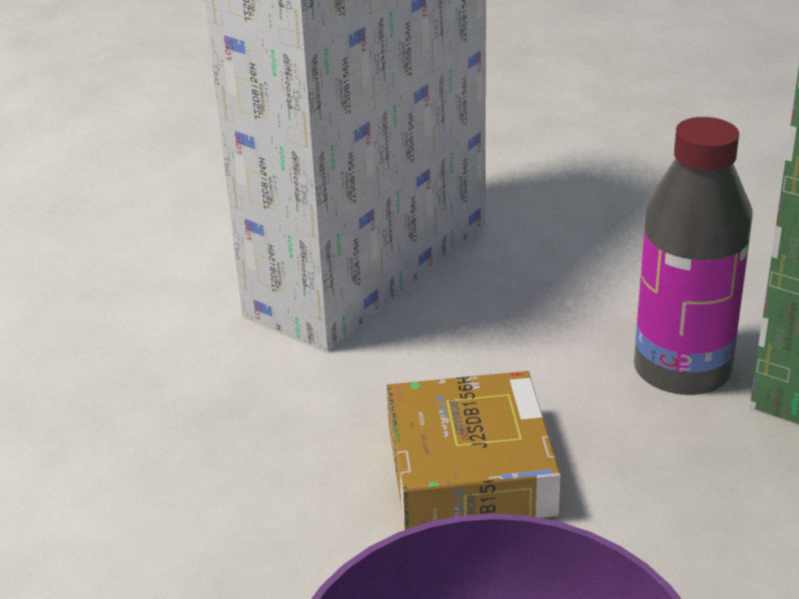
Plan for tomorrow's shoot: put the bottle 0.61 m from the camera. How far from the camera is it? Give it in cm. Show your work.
True size ≈ 5.1 cm
Opposite edges: (642, 251), (746, 260)
Size in pixels = √((746 - 642)² + (260 - 251)²) = 104 px
Focal length ≈ 1320 px
Distance from the camera = focal length · true size / size in pixels = 1320 · 5.1 / 104 = 64.7 cm
